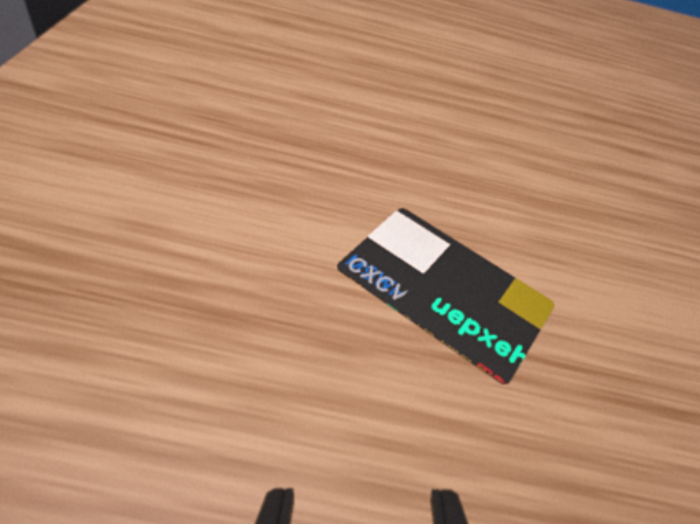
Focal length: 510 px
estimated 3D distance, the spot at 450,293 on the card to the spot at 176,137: 15.7 cm.
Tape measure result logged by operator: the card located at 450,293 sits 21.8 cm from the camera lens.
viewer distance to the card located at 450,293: 21.8 cm.
